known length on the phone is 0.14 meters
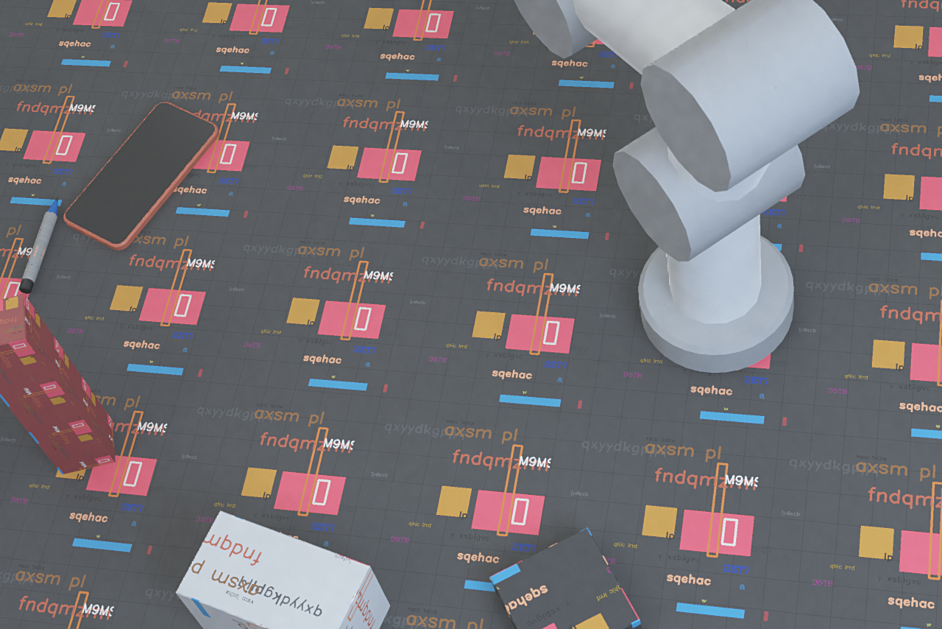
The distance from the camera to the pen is 1.43 meters.
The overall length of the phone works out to 0.14 meters.
